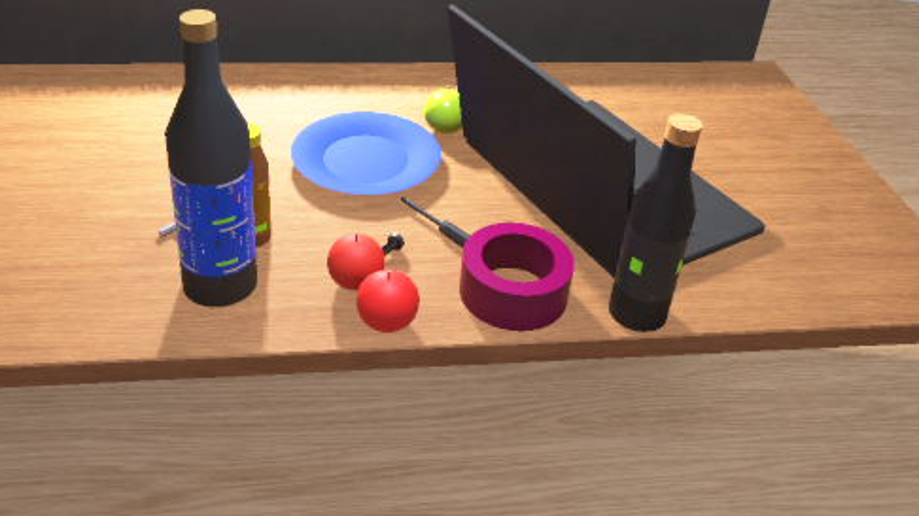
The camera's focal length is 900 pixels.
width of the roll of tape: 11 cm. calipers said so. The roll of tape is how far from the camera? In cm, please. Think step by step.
Physical span = 11.0 cm (your figure)
Edge pixels: (462, 267), (570, 285)
Span in pixels = sqrt((570 - 462)**2 + (285 - 267)**2) = 109 px
Distance = focal length * physical span / span in pixels = 900 * 11.0 / 109 = 90.8 cm
